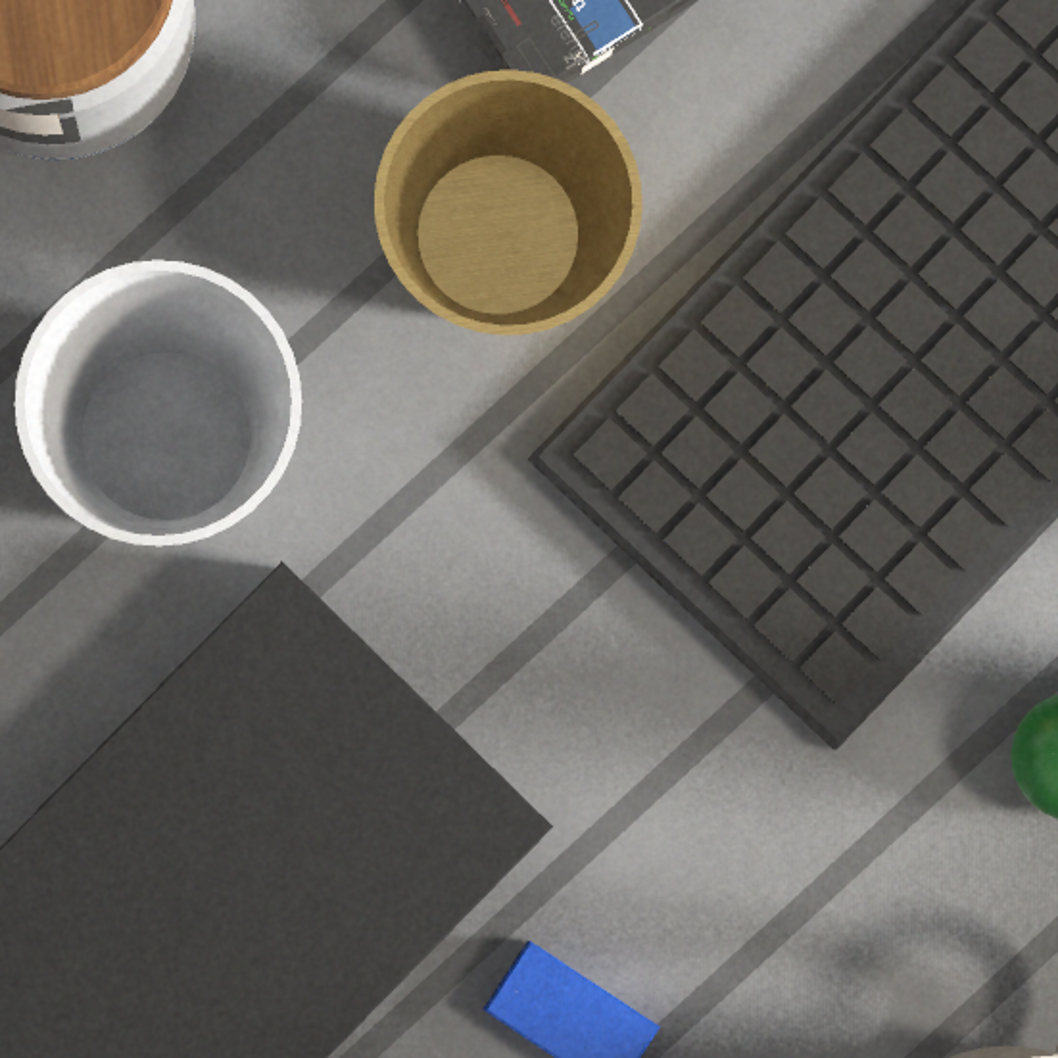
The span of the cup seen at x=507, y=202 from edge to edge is 0.08 m.
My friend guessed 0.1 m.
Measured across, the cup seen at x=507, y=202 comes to 0.08 m.
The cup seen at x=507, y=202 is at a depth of 1.66 m.
